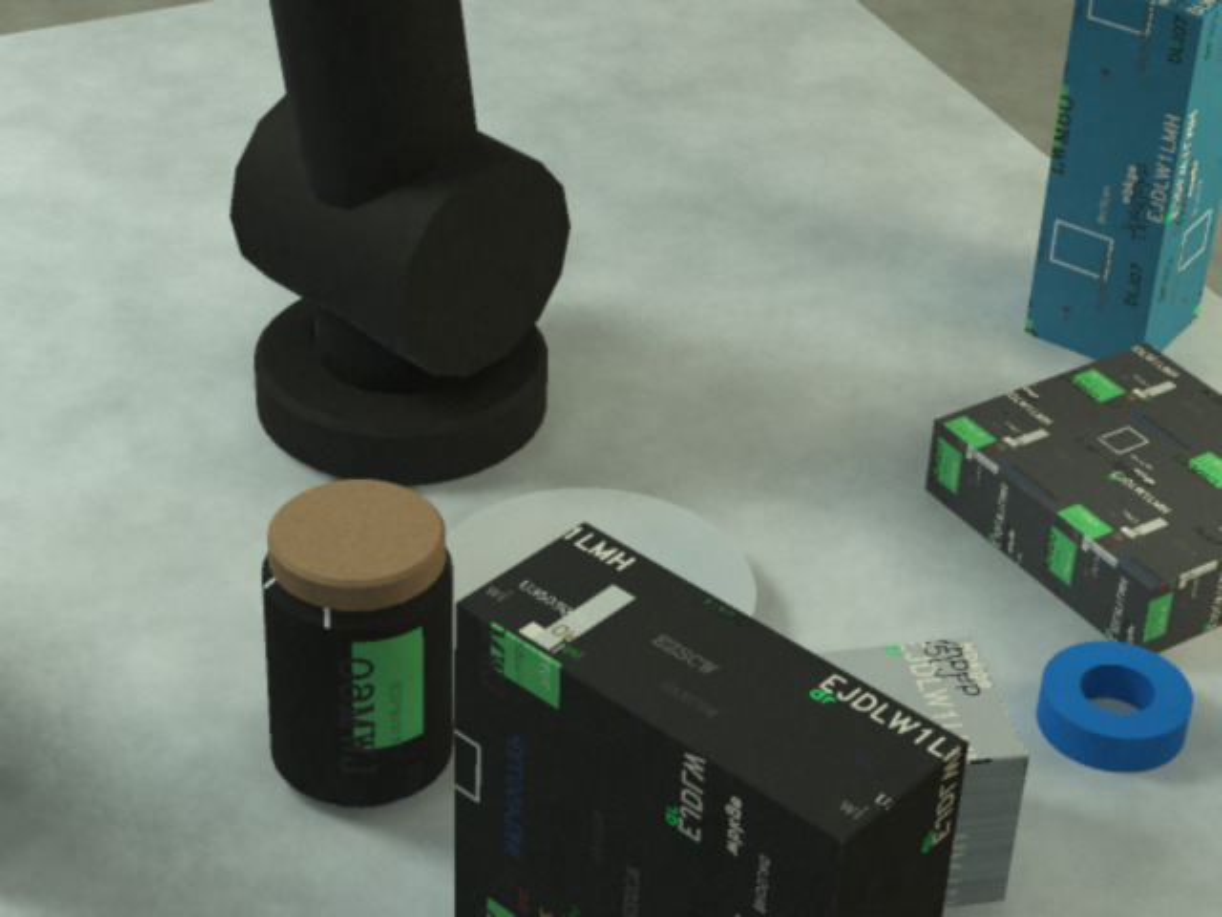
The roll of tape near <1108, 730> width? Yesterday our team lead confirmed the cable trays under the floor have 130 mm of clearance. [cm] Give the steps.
Distance from the camera ≈ 109.4 cm
Opposite edges: (1039, 690), (1188, 723)
Size in the image = √((1188 - 1039)² + (723 - 690)²) = 153 px
Focal length ≈ 2610 px
True size = distance from the camera · size in the image / focal length = 109.4 · 153 / 2610 = 6.4 cm
